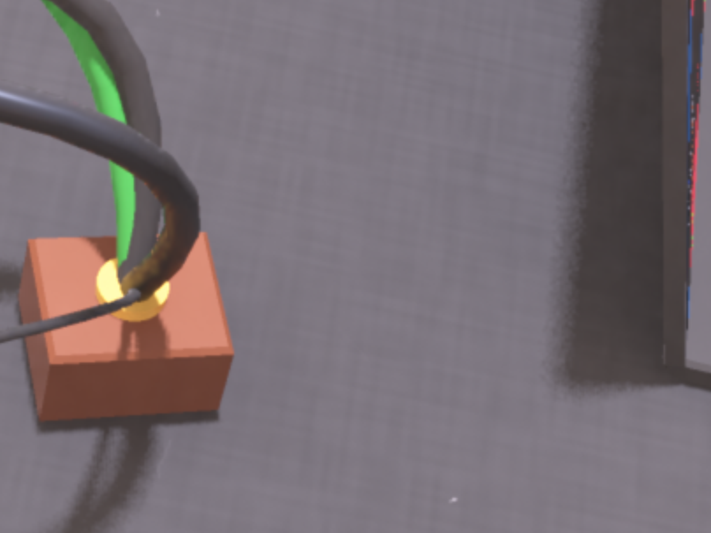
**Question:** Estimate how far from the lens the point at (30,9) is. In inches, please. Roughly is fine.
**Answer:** 39 inches

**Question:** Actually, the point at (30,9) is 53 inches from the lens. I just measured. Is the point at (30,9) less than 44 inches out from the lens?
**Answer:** no

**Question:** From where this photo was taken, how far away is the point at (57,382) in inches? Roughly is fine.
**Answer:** 46 inches

